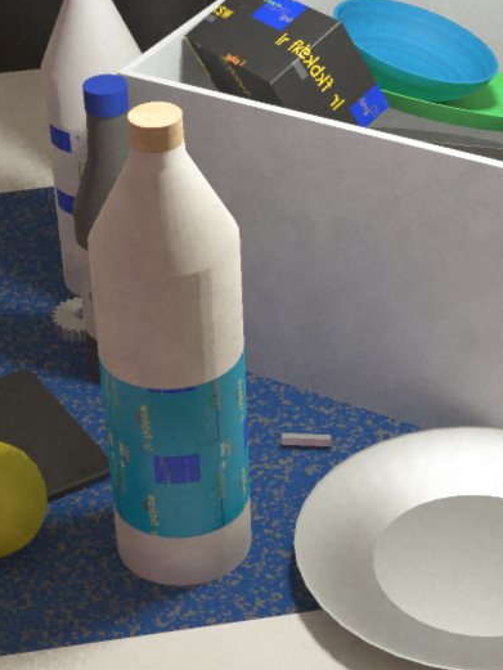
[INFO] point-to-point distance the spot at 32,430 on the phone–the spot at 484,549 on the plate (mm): 331
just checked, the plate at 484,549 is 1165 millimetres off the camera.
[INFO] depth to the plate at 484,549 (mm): 1165
